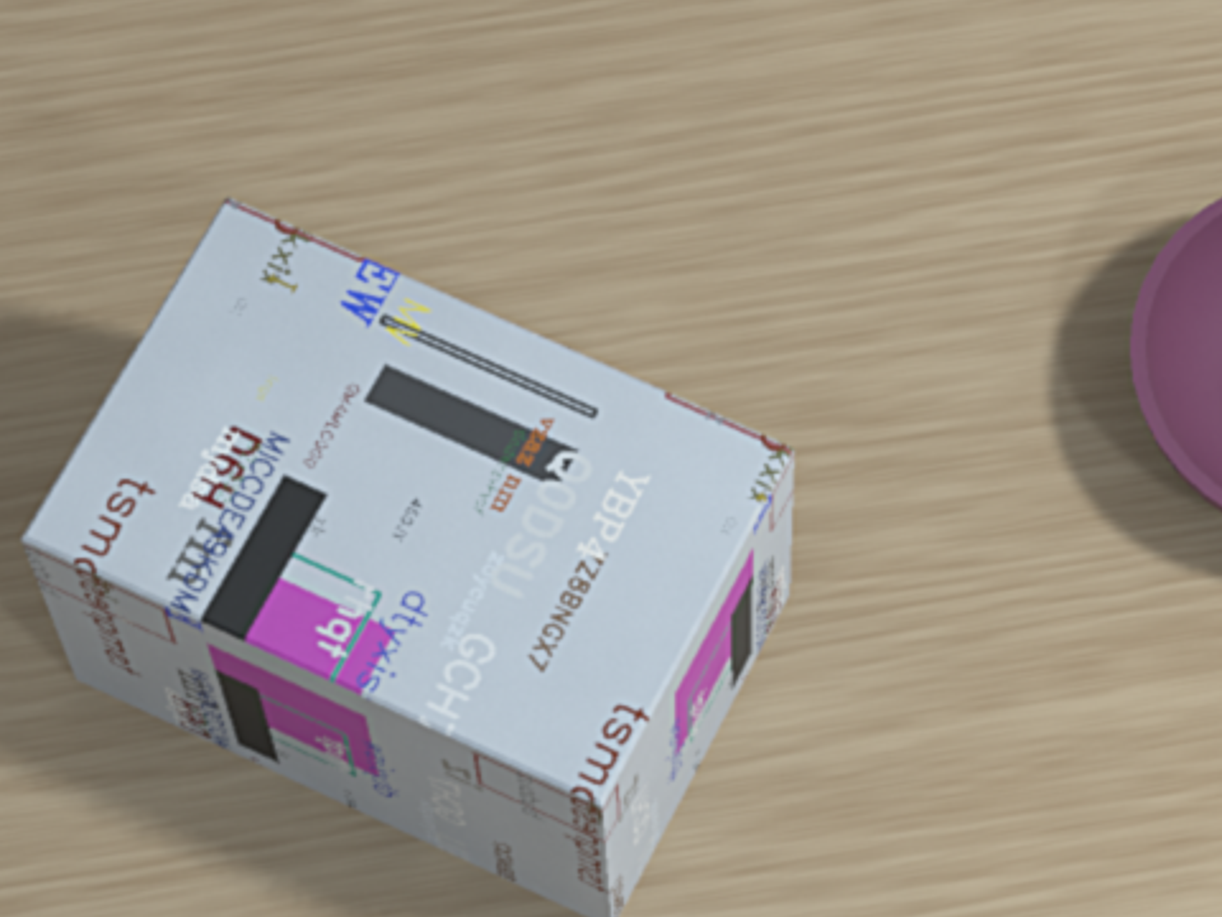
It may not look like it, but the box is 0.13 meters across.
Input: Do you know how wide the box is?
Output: 0.13 meters
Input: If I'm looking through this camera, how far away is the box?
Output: roughly 0.721 meters
